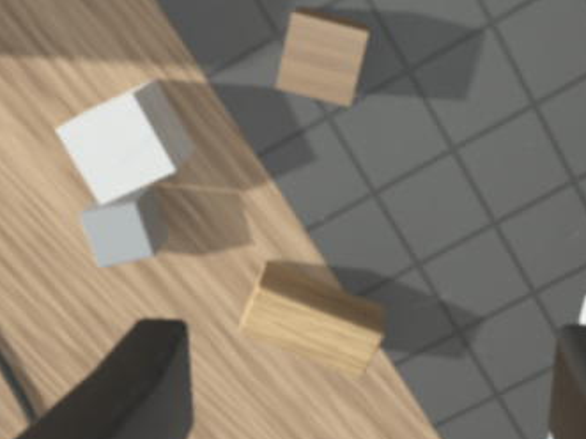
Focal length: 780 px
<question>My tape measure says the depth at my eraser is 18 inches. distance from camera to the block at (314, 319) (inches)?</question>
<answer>14.6</answer>
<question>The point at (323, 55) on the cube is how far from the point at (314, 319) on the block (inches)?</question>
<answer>4.9</answer>
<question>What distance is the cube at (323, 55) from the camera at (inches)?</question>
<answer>13</answer>
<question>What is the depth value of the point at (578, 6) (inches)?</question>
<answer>13.5</answer>
